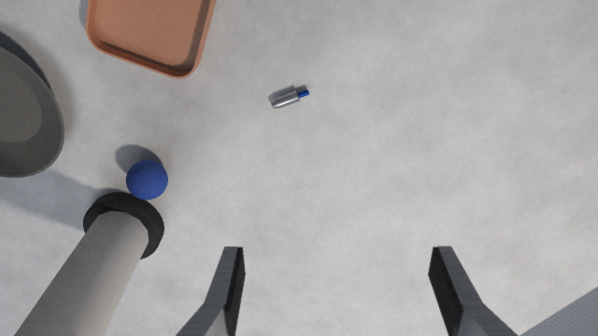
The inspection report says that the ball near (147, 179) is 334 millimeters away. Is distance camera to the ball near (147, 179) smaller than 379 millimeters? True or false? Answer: True
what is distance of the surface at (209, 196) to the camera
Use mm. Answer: 375 millimeters
